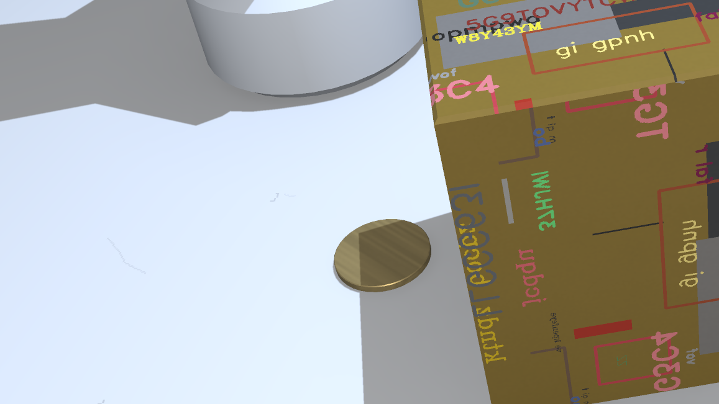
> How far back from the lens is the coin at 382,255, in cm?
27.6 centimeters.
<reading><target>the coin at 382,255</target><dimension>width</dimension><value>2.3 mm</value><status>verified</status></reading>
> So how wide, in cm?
That 2.3 mm doesn't fit this picture. I'd estimate 2.3 centimeters.
